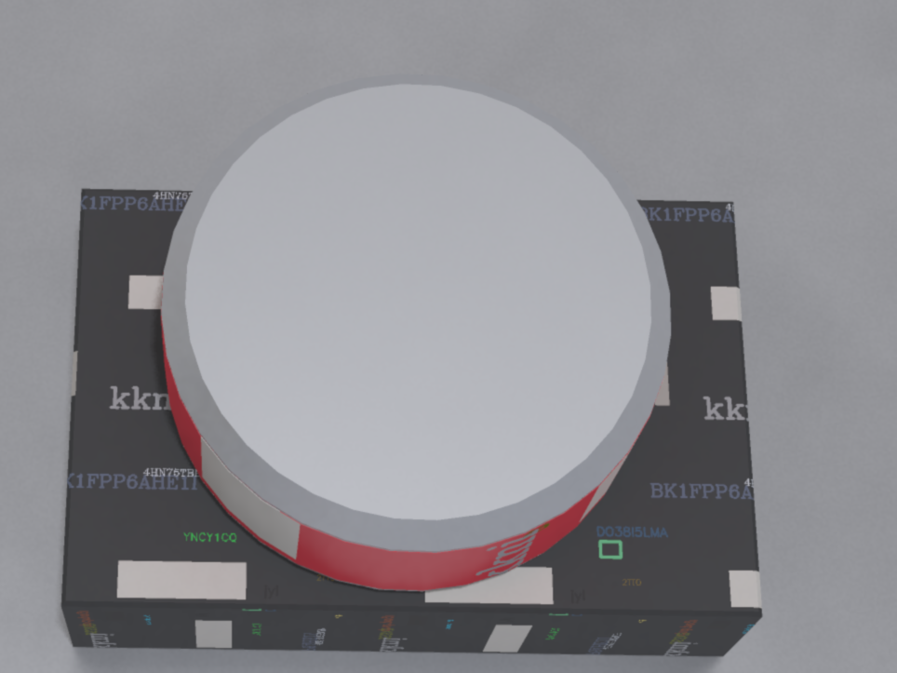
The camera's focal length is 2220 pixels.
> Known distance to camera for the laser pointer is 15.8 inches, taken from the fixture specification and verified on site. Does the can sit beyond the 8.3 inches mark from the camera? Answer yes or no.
yes
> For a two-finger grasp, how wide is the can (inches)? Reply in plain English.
3.3 inches, roughly.
